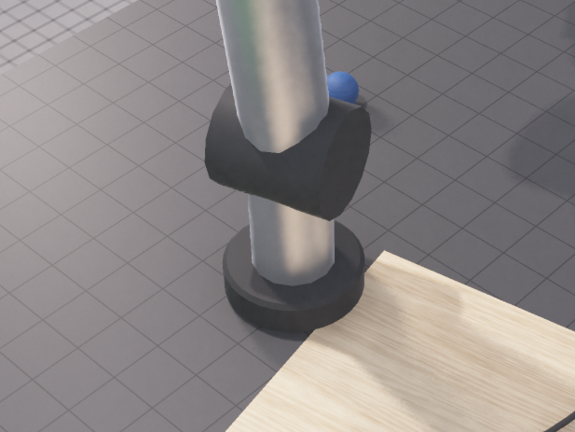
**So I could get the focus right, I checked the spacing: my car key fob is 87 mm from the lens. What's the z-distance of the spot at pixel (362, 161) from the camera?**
Estimated at 1157 mm.

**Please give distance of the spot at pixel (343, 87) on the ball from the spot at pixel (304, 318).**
Just about 318 mm.

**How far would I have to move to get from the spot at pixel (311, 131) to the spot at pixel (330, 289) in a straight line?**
172 mm

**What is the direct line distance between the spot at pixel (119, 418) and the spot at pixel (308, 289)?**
roughly 197 mm

